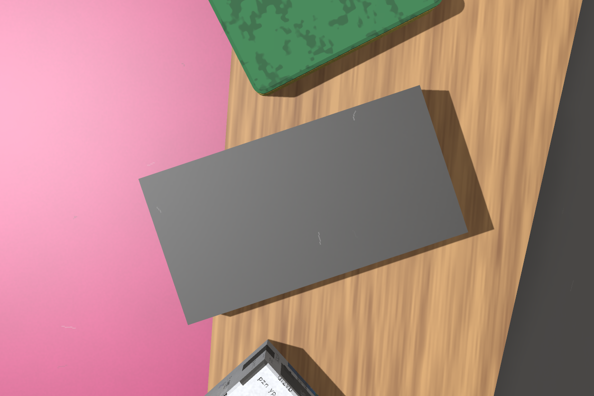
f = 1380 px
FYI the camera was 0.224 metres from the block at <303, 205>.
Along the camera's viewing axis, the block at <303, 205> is 0.224 metres out.
